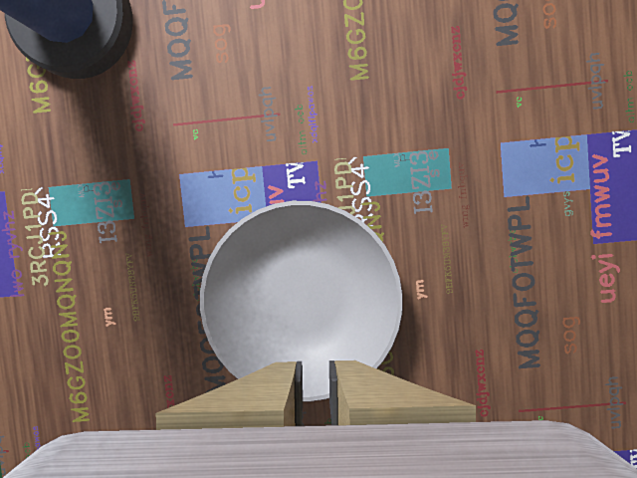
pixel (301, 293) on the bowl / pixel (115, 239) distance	0.155 metres.
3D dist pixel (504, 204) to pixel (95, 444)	0.332 metres.
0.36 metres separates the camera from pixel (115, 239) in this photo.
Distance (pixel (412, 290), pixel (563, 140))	0.165 metres.
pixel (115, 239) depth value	0.36 metres.
